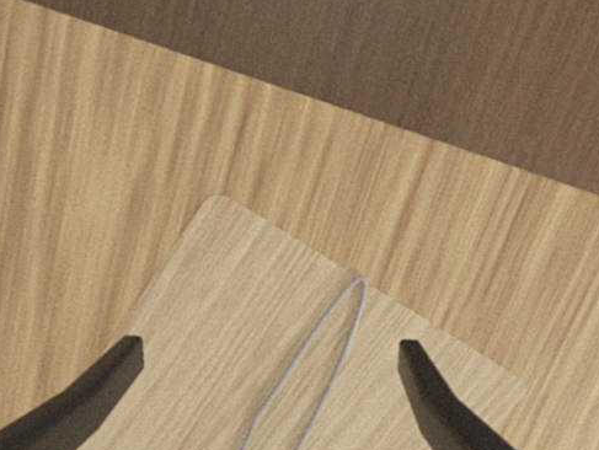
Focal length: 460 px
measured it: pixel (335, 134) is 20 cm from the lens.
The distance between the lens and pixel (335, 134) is 20 cm.
